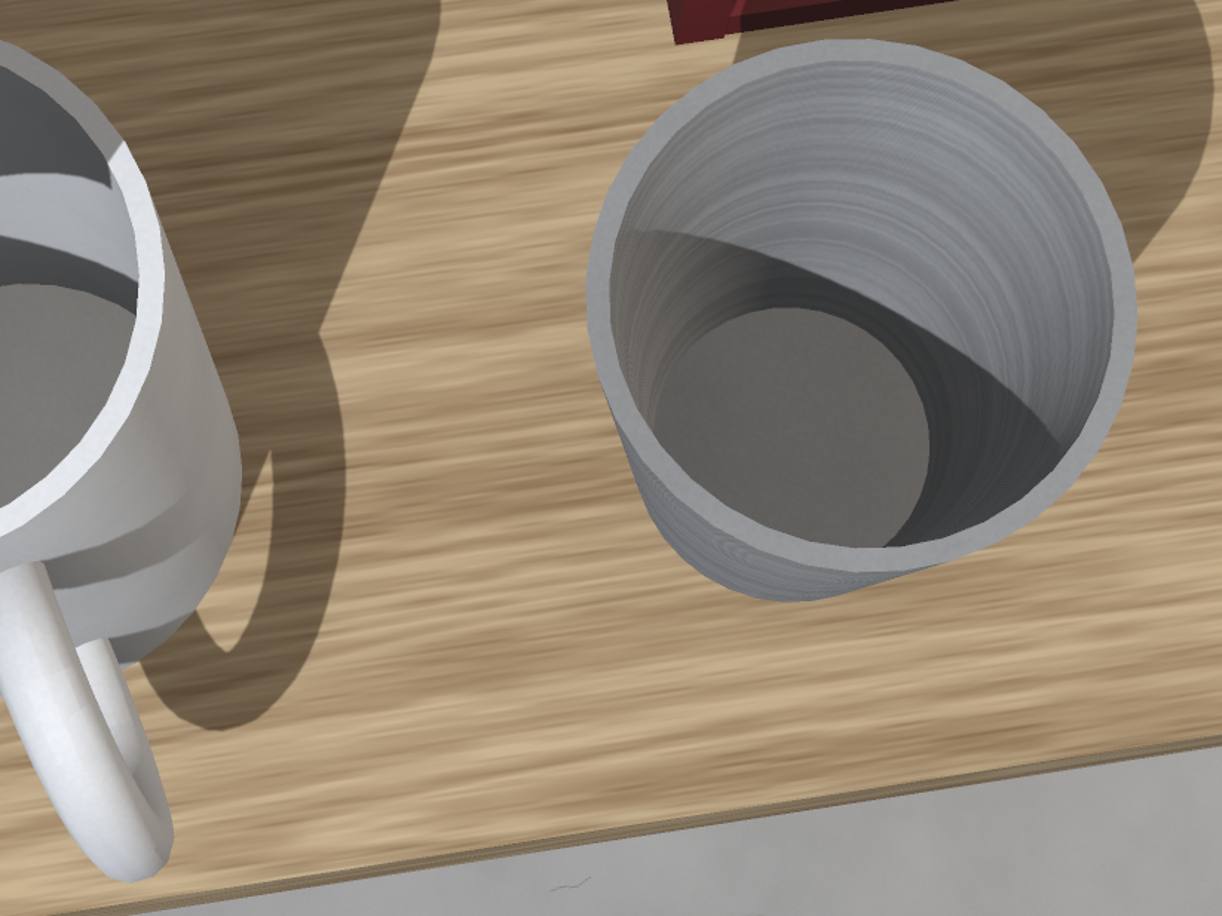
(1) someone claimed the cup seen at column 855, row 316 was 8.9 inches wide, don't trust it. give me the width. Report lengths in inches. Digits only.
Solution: 2.8
